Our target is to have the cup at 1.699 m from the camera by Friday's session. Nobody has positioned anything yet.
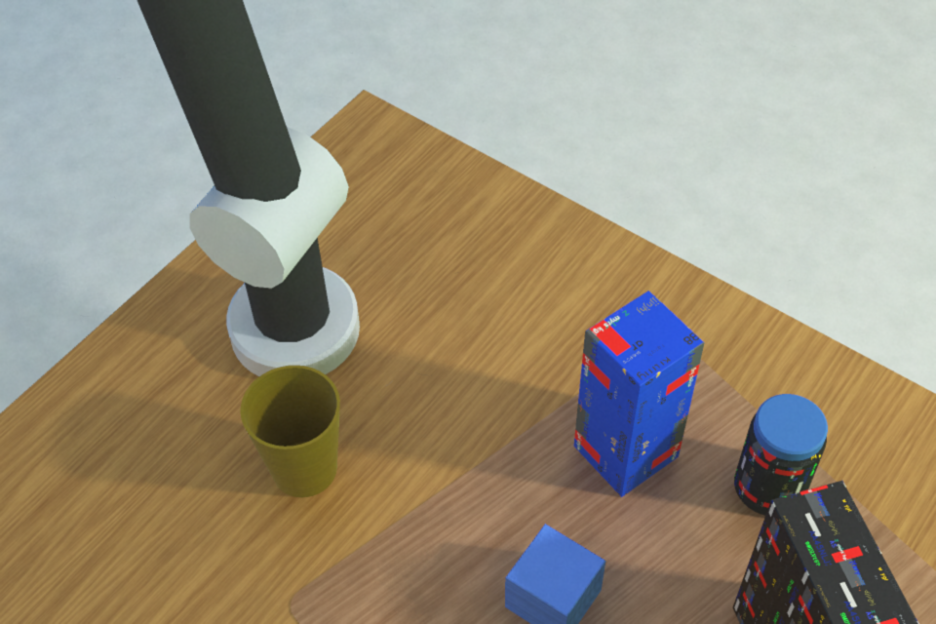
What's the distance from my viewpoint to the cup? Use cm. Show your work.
Real size ≈ 12.4 cm
Edges: (270, 371), (331, 482)
Apparent size = √((331 − 270)² + (482 − 371)²) = 127 px
Focal length ≈ 1300 px
Depth = focal length × real size ÷ apparent size = 1300 × 12.4 ÷ 127 = 126.9 cm
